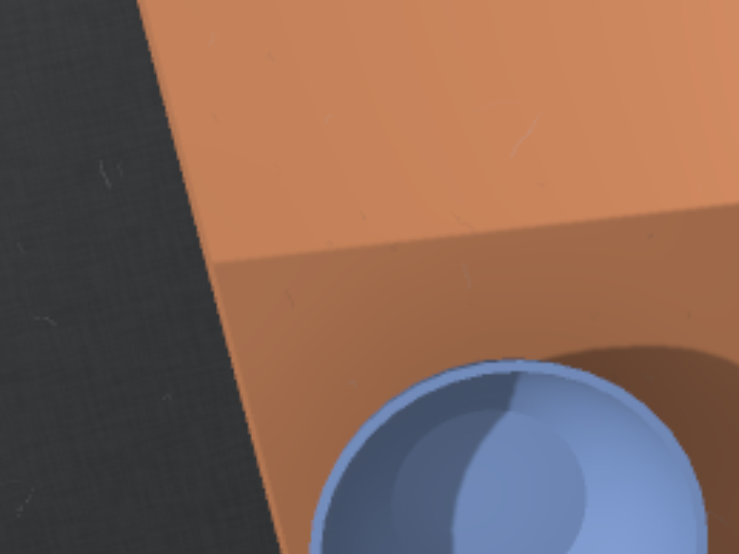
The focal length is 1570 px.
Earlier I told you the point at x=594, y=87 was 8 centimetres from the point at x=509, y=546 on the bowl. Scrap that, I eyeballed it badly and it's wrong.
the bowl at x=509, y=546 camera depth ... 47 centimetres
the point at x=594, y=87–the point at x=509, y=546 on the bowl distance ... 14 centimetres
